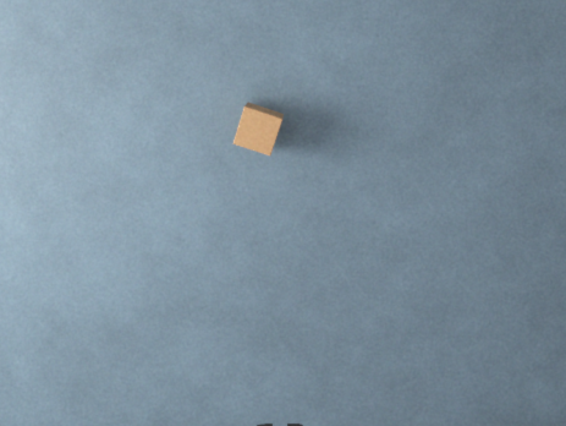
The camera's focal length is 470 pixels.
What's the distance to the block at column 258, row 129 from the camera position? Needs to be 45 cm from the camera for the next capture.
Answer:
It's roughly 32.5 cm from the lens.
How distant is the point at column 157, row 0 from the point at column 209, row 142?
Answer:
Around 10.7 cm.
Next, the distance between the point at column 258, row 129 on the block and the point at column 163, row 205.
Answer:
About 10.6 cm, straight-line.
